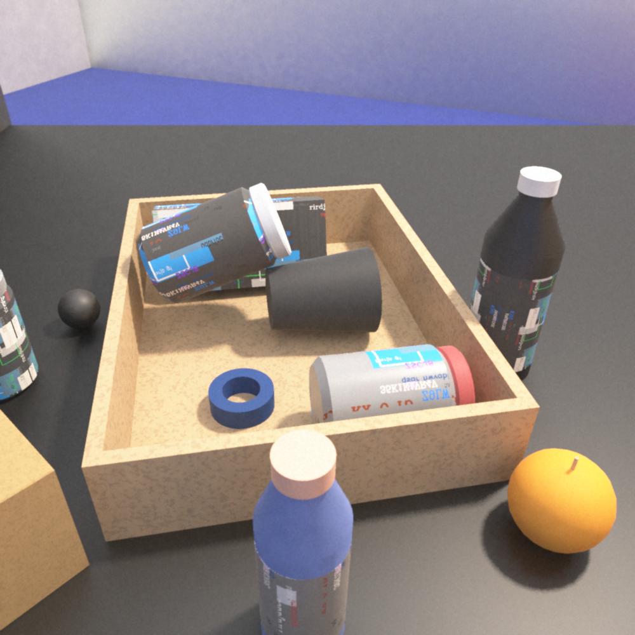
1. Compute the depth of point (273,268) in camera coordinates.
Approx. 54.4 centimeters.
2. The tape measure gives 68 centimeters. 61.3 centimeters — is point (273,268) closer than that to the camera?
No.
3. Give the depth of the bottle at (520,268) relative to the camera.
Approx. 57.4 centimeters.
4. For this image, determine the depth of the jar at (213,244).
Approx. 63.6 centimeters.
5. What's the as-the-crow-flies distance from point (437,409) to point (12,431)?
Approx. 33.5 centimeters.
